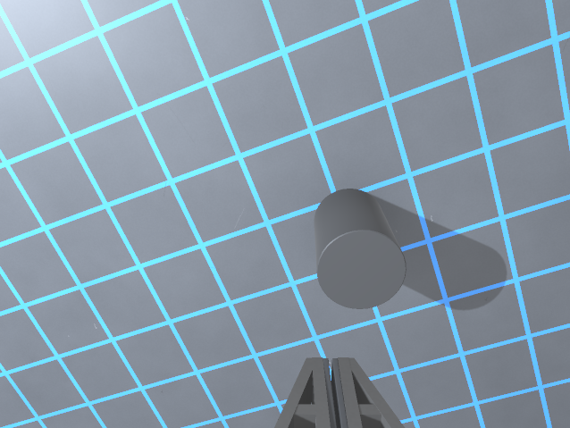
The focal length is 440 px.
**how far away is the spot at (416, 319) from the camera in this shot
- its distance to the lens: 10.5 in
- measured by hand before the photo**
10.5 in

